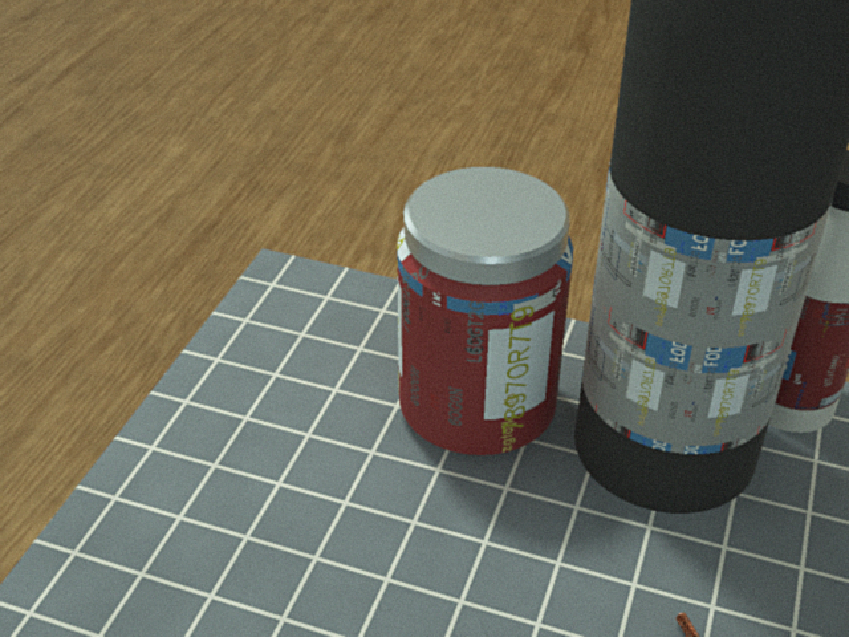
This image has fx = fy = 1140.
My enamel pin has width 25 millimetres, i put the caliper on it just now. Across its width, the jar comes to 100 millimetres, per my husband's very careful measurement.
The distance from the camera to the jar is 640 millimetres.
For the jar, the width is 100 millimetres.
